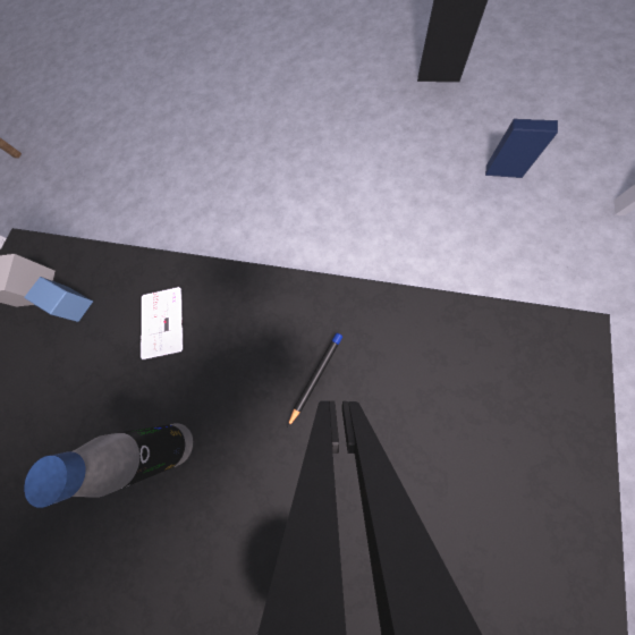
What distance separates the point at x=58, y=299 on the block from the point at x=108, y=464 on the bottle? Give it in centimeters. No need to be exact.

roughly 24 cm

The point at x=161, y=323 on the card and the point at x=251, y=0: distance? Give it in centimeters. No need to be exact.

The distance is about 270 cm.

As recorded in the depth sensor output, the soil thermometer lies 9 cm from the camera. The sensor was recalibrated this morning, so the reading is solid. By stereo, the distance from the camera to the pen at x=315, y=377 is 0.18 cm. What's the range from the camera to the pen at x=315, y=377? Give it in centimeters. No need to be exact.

0.18 cm can't be right. It looks like about 30 cm.

